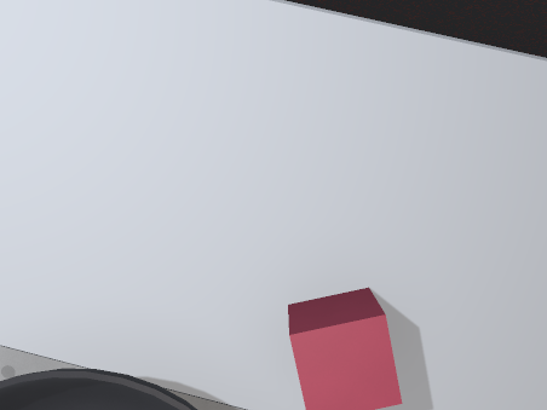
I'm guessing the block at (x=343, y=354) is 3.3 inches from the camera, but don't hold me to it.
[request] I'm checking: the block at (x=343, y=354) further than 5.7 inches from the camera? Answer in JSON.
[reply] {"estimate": true}
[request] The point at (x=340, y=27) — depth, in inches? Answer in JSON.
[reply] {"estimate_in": 10.2}
